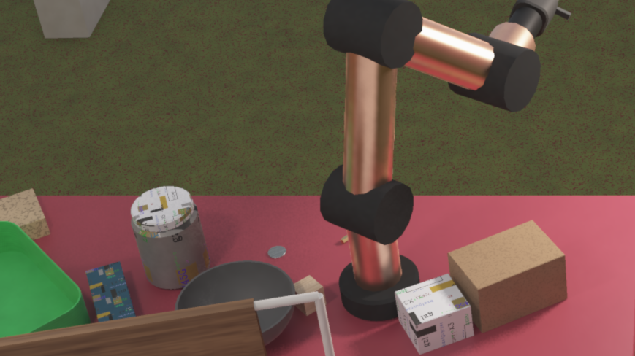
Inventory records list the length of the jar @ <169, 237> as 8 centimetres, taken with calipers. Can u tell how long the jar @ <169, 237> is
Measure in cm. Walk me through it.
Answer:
True size = 8.0 cm (given)
So the length is 8.0 cm.
